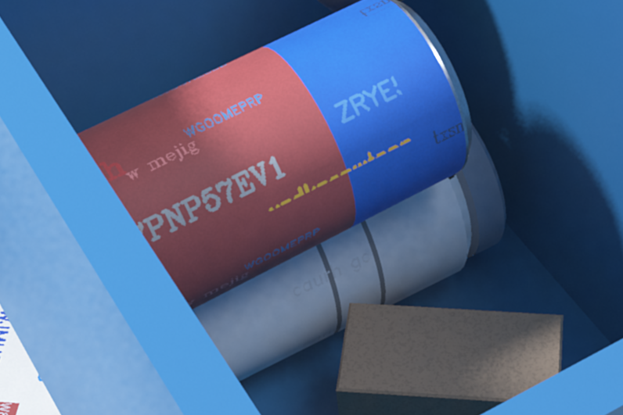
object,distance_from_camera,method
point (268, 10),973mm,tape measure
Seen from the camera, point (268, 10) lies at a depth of 973mm.
